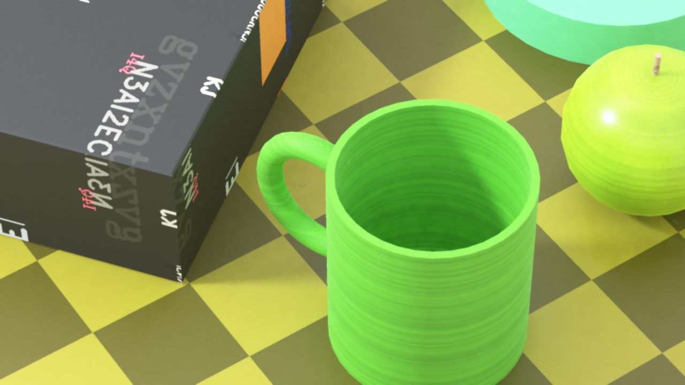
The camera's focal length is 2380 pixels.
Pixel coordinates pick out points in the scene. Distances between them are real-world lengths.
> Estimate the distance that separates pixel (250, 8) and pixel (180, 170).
84 mm
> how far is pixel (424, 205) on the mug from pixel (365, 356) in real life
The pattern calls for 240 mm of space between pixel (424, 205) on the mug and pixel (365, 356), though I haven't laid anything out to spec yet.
69 mm
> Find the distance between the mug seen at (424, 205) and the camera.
904 mm
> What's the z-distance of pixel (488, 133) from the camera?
864 mm
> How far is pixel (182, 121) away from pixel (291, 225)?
58 mm
